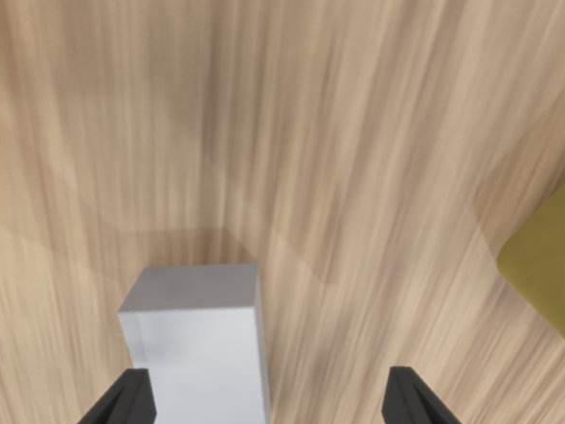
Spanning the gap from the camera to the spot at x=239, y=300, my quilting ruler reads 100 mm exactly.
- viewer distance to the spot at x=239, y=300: 100 mm
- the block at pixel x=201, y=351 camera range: 104 mm
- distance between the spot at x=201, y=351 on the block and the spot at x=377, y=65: 95 mm
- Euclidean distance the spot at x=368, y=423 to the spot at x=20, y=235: 156 mm
